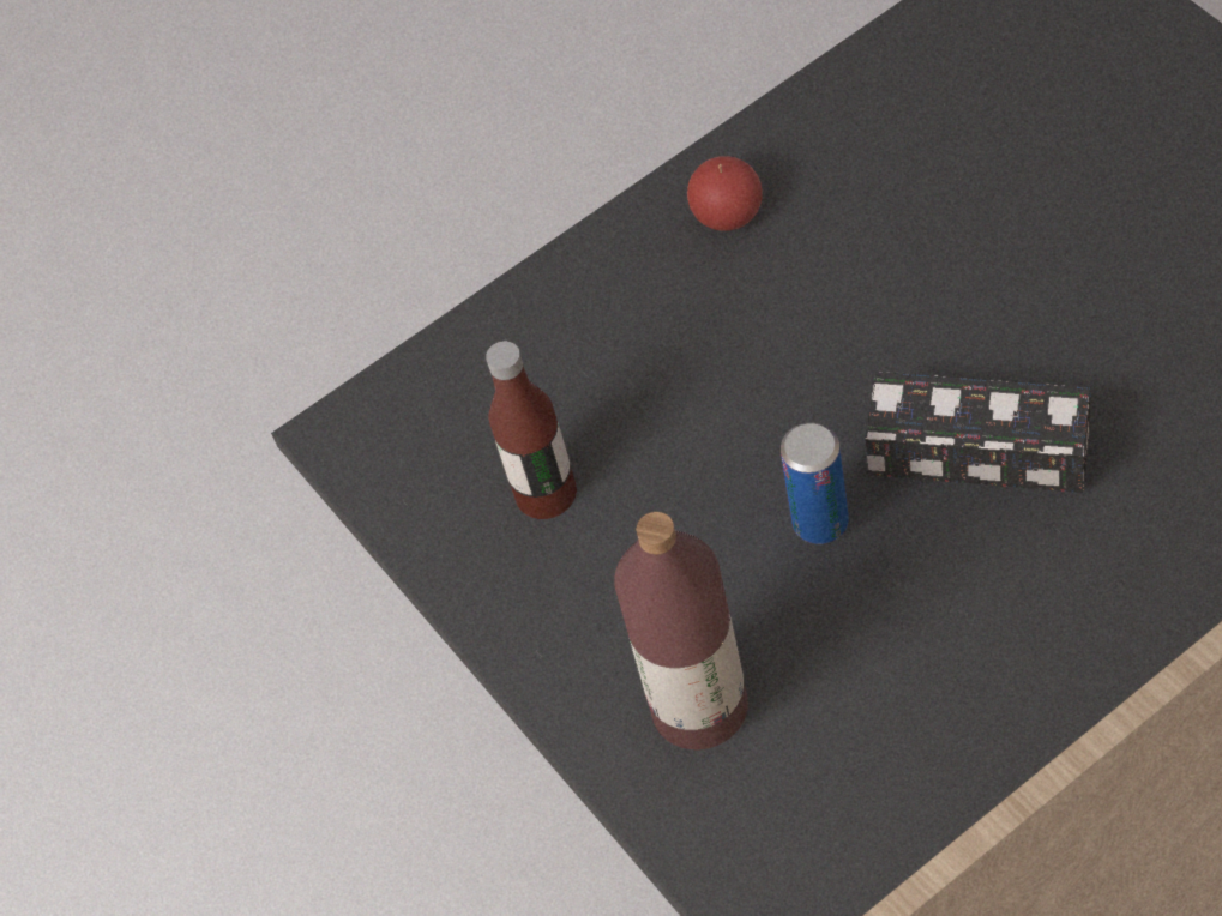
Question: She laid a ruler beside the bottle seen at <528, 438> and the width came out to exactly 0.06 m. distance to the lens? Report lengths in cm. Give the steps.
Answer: Actual size = 6.0 cm, as given
Edges: (495, 440), (556, 419)
Size in the image = sqrt((556 - 495)^2 + (440 - 419)^2) = 65 px
Focal length: about 2490 px
Depth = focal length * actual size / size in the image = 2490 * 6.0 / 65 = 229.8 cm
